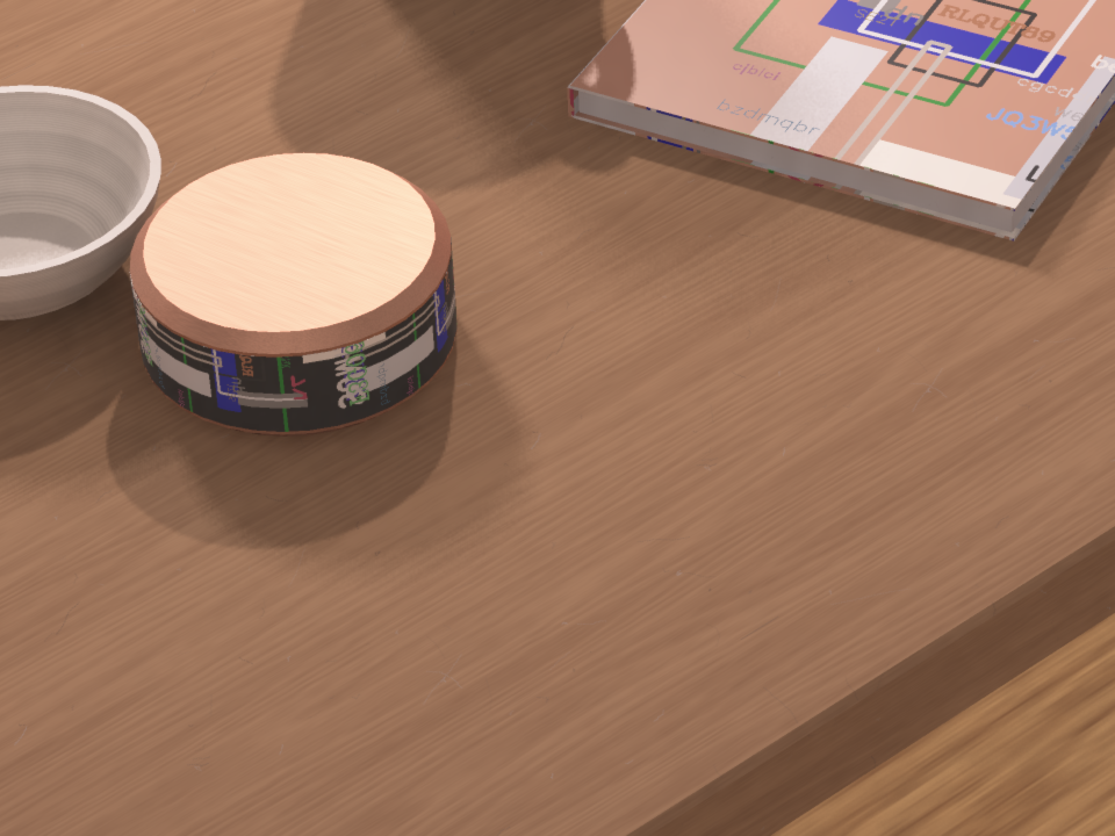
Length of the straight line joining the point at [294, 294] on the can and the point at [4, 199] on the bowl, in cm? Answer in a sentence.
It's about 12.5 centimeters.

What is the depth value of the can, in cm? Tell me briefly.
Roughly 106.4 centimeters from the viewpoint.

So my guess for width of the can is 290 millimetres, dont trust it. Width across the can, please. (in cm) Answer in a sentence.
I'd say 8.3 centimeters.

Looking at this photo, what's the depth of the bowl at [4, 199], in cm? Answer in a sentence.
The camera is 115.3 centimeters from the bowl at [4, 199].

